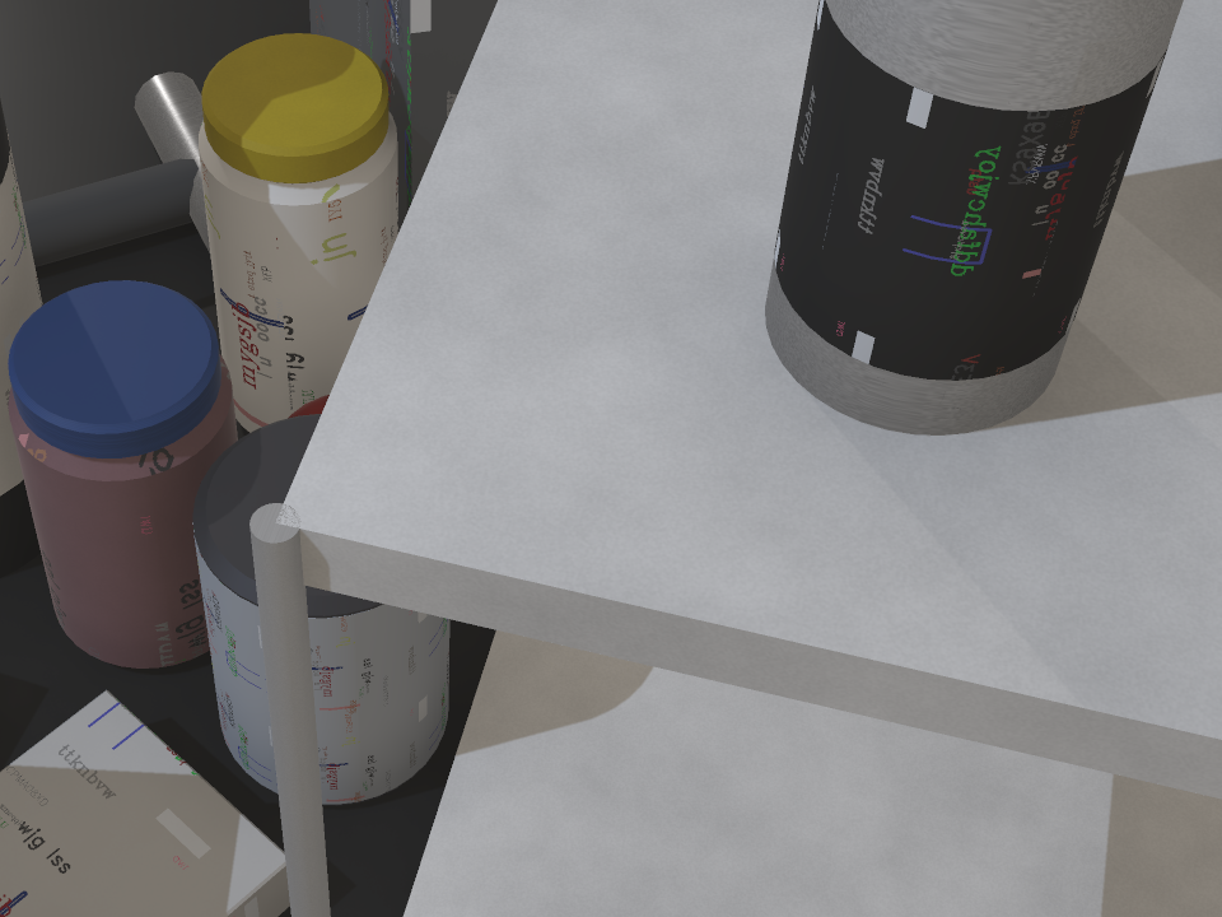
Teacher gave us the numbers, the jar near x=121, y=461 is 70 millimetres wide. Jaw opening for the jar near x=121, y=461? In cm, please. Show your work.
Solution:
Real size ≈ 7.0 cm (your figure)
There's nothing to calculate: the width is 7.0 cm.
